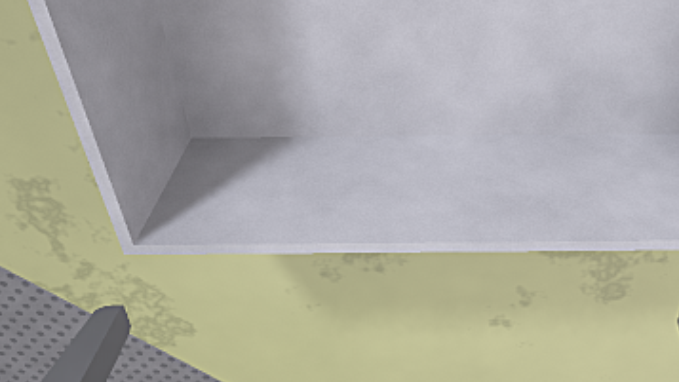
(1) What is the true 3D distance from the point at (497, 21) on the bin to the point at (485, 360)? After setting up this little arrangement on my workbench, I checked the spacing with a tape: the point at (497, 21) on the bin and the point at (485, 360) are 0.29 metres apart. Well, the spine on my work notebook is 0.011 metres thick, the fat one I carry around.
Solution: 0.29 metres.
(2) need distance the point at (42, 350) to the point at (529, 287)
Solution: Approximately 1.878 metres.
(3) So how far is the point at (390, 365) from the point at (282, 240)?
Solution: Approximately 0.247 metres.
